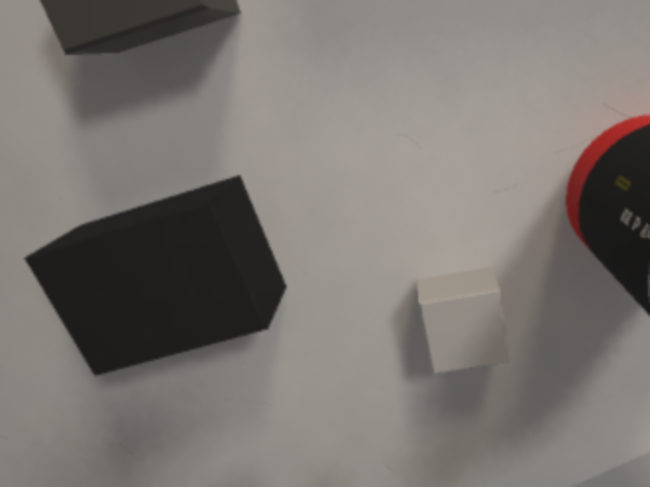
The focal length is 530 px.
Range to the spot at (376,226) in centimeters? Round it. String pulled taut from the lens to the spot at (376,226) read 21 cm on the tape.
21 cm.
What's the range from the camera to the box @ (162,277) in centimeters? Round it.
19 cm.
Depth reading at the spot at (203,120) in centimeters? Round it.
20 cm.
